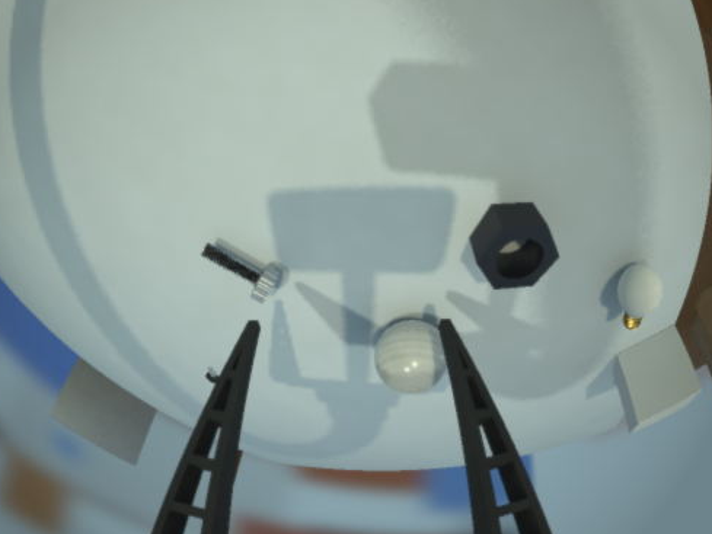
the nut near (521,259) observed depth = 11.1 cm
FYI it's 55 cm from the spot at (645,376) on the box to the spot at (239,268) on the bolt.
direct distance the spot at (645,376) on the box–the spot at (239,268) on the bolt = 55 cm
